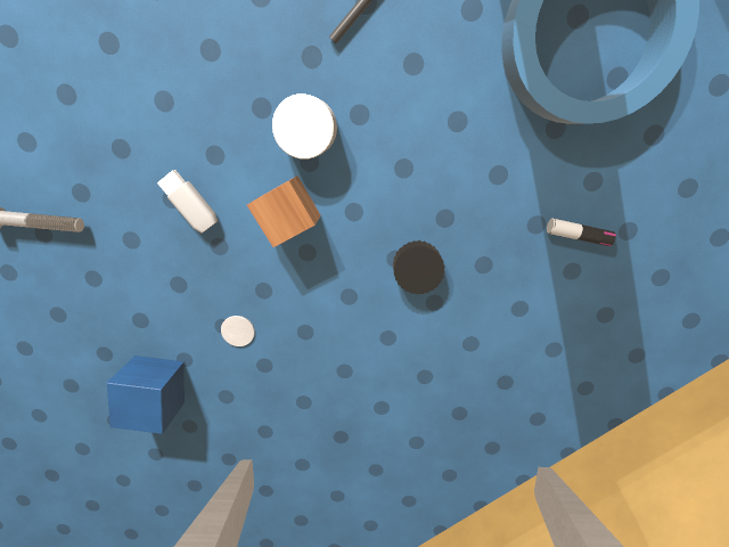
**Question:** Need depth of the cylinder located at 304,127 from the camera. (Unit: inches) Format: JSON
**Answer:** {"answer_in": 10.3}

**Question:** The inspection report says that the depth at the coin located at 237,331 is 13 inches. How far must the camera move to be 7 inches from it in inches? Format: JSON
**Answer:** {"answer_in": 6}

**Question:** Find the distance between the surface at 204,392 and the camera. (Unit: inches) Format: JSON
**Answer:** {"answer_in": 13.8}

